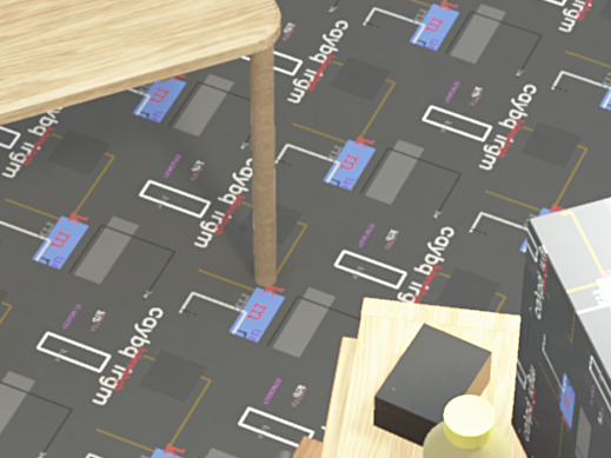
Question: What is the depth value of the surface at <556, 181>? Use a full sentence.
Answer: In camera coordinates, the surface at <556, 181> has a depth of 3.94 meters.

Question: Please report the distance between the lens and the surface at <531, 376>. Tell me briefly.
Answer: The surface at <531, 376> is at a depth of 1.86 meters.

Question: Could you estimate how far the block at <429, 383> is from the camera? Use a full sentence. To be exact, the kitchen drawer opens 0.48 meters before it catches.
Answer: The z-distance from the camera to the block at <429, 383> is 1.92 meters.

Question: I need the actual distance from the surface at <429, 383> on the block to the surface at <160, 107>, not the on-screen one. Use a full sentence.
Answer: The surface at <429, 383> on the block and the surface at <160, 107> are 2.13 meters apart.

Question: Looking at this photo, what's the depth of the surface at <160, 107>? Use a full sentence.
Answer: The surface at <160, 107> has a depth from the camera of 4.02 meters.

